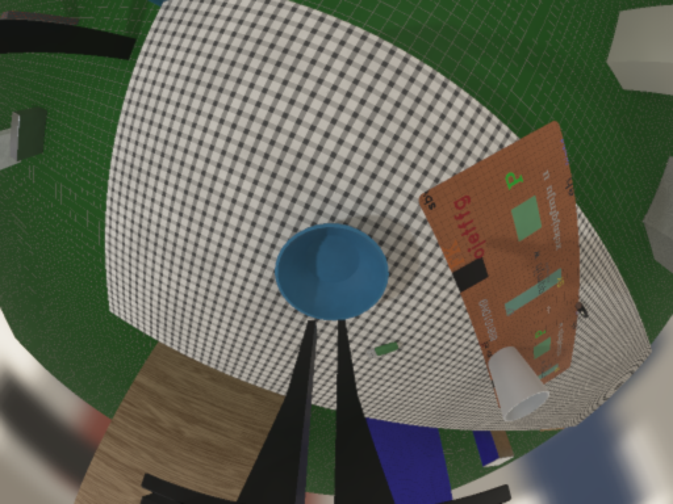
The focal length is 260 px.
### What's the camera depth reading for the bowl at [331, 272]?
approx. 28.8 cm

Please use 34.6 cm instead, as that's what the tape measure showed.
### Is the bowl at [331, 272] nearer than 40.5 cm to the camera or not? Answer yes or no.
yes

